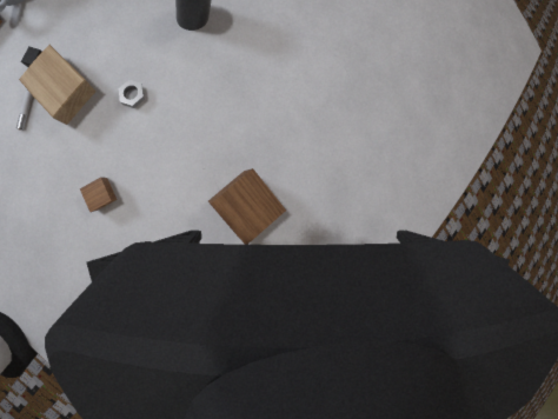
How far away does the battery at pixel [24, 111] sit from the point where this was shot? 24.8cm
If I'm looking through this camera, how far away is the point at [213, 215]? 32.9cm
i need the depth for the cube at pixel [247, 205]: 28.7cm
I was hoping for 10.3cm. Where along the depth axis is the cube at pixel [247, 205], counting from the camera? 28.7cm
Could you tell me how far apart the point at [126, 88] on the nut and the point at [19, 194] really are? 17.4cm
